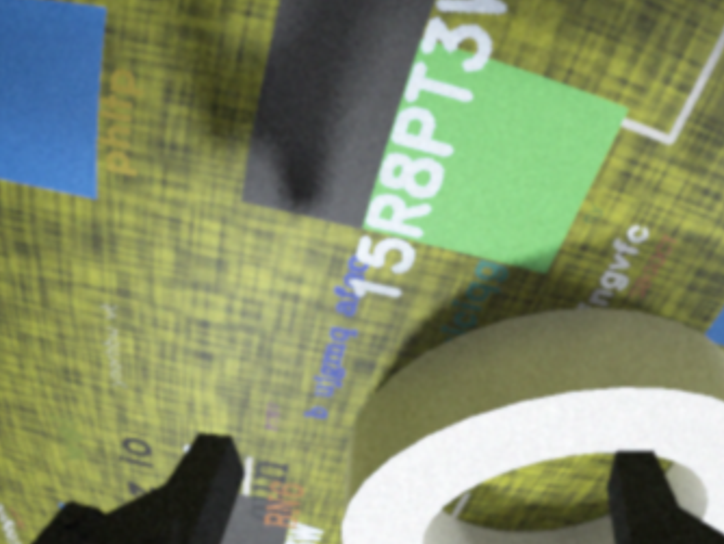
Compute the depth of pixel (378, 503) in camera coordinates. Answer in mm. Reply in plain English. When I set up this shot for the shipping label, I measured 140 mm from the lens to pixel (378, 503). Depth: 140 mm.
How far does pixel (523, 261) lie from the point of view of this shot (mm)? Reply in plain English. That's 127 mm.
